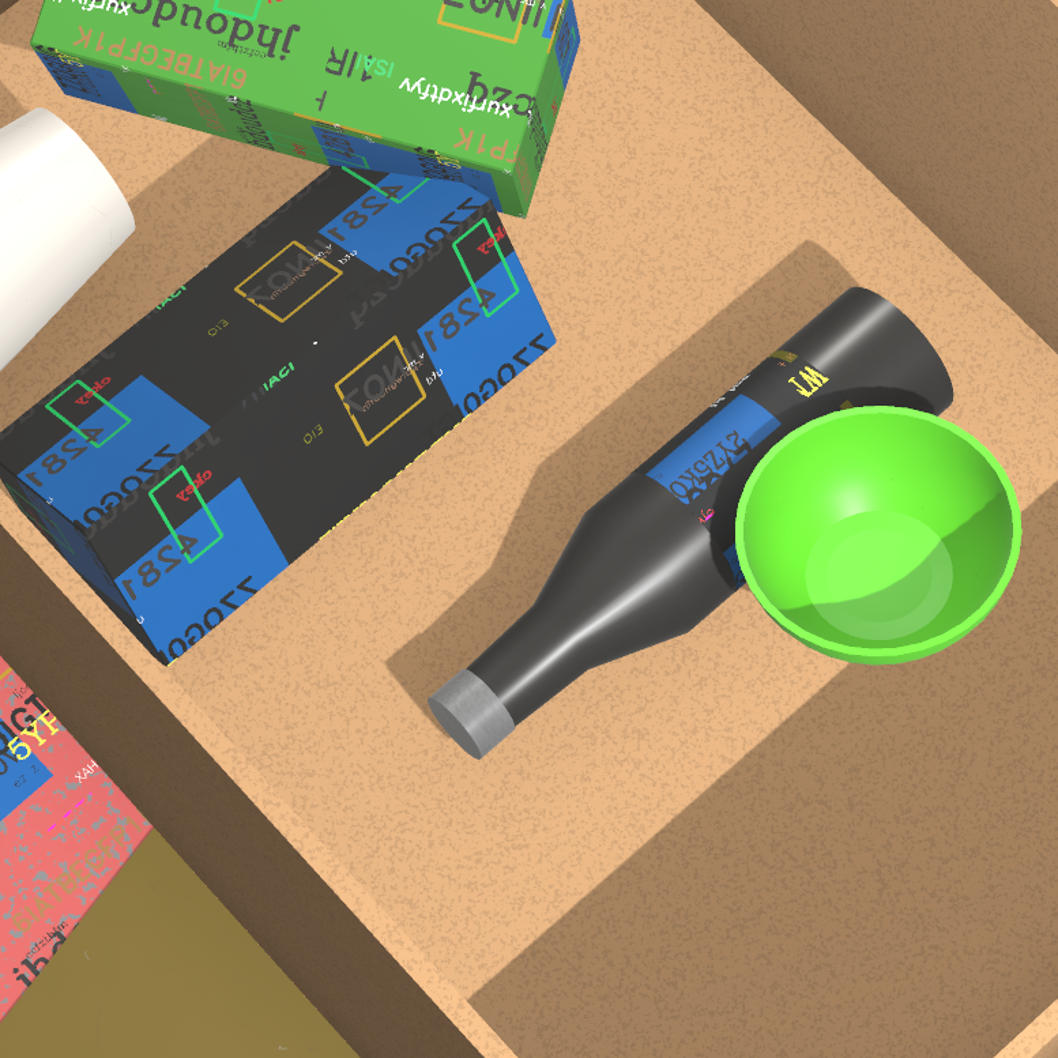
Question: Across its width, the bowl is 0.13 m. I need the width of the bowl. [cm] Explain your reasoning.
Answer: Physical size = 13.0 cm, as given
So the width is 13.0 cm.
